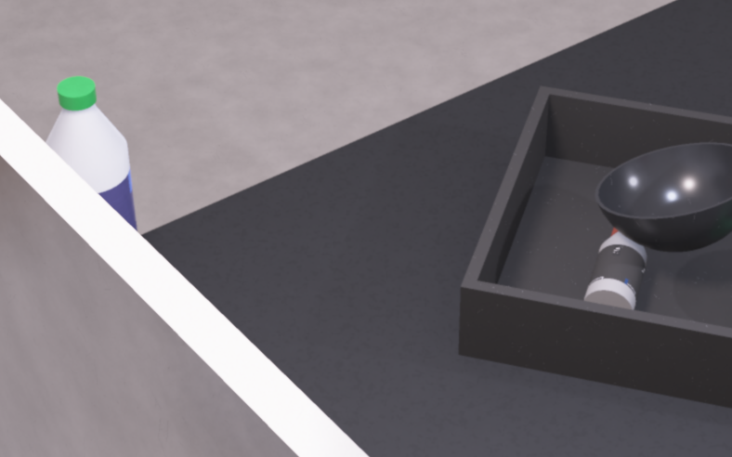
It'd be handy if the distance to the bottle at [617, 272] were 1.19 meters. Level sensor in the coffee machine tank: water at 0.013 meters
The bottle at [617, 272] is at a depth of 1.44 meters.
